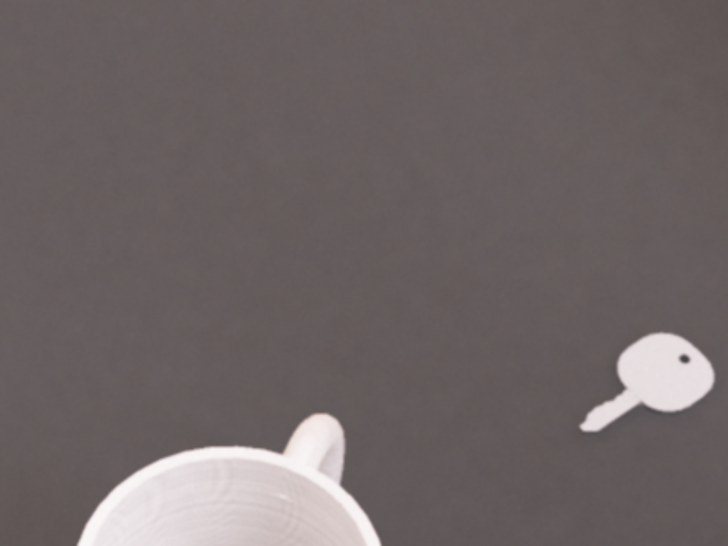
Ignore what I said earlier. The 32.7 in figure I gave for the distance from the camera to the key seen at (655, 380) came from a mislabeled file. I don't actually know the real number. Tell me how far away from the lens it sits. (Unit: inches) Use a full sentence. The distance from the camera to the key seen at (655, 380) is 30.7 in.
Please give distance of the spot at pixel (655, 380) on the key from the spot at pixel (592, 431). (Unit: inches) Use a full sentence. The direct distance between the spot at pixel (655, 380) on the key and the spot at pixel (592, 431) works out to 1.1 in.
